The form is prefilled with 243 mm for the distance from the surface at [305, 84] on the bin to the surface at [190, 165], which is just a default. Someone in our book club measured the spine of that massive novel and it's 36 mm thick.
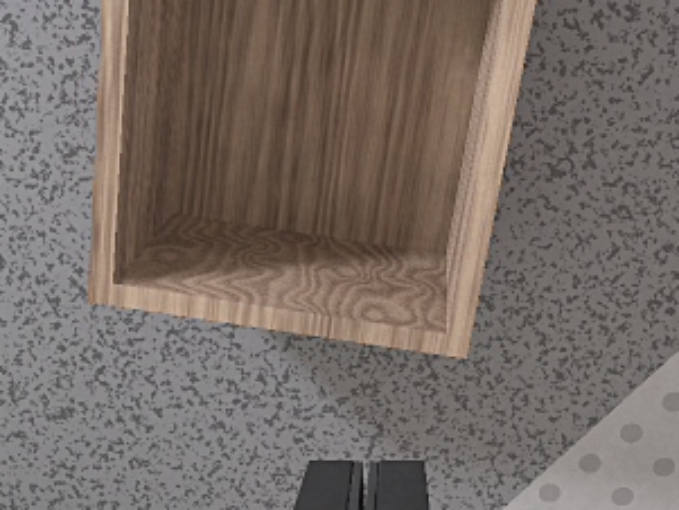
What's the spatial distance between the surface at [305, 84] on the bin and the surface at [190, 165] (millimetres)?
47
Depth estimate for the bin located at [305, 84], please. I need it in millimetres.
283
